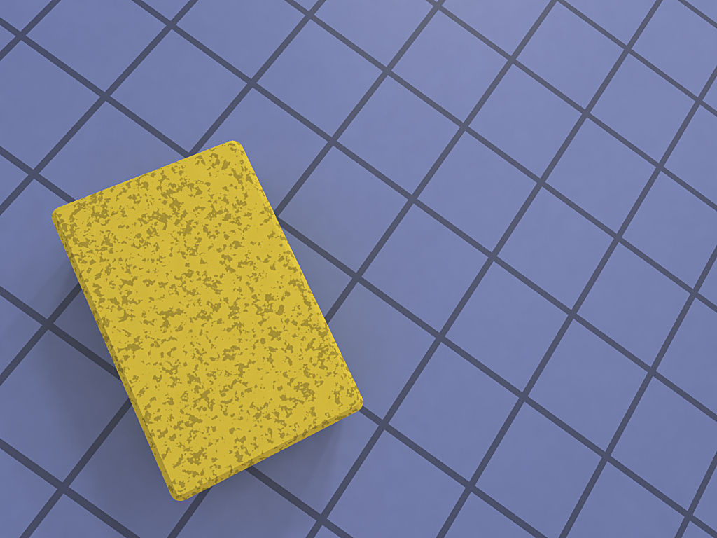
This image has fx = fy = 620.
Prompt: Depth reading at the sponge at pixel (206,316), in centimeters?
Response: Approximately 20cm.

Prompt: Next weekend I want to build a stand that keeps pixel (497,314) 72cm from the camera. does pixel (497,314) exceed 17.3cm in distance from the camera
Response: Yes.

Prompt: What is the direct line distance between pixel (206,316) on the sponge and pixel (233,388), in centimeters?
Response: Approximately 2.4cm.

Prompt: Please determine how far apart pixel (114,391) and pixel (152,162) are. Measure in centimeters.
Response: Approximately 8.9cm.

